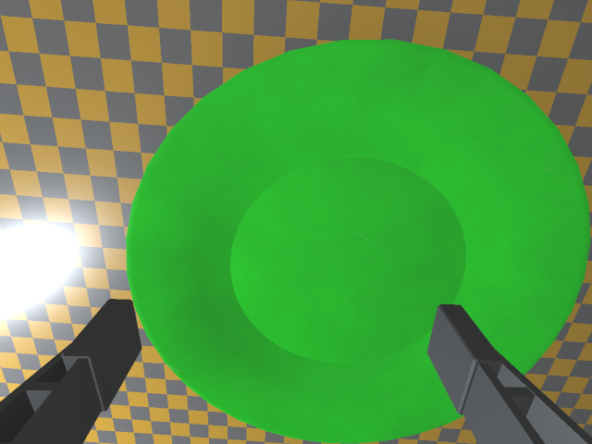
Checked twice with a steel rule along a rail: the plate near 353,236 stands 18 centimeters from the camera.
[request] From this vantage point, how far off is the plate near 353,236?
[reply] 18 centimeters
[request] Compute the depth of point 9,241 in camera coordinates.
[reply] around 19.1 centimeters
